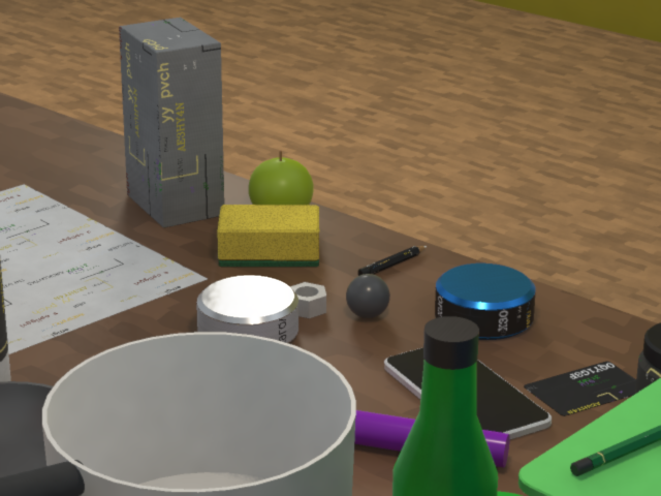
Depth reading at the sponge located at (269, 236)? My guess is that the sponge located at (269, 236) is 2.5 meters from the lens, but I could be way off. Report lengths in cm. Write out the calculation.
True size ≈ 9.1 cm
Edges: (218, 236), (318, 236)
Size in pixels = 318 − 218 = 100 px
Focal length ≈ 1630 px
Depth = focal length × true size / size in pixels = 1630 × 9.1 / 100 = 148.3 cm
